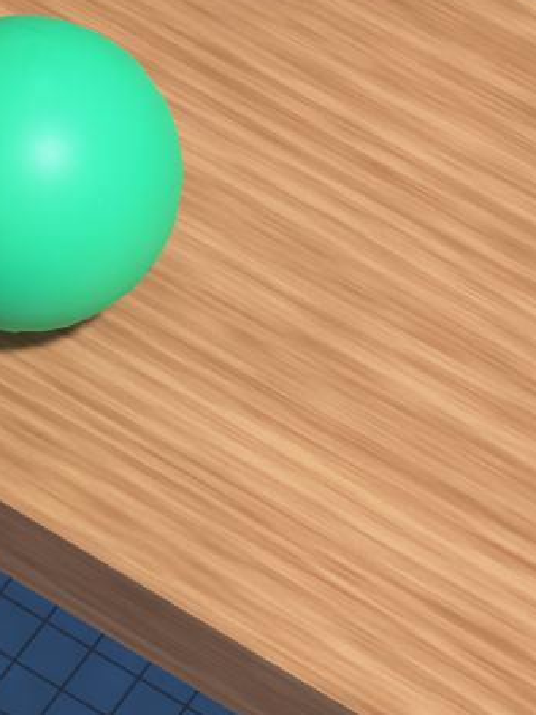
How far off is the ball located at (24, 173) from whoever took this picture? About 26.8 in.
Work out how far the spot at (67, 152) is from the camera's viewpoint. About 26.8 in.
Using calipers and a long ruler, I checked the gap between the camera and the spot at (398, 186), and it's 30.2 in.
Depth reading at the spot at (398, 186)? 30.2 in.
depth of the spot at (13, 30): About 27.4 in.
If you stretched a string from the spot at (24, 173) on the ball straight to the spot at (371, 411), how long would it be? About 3.9 in.
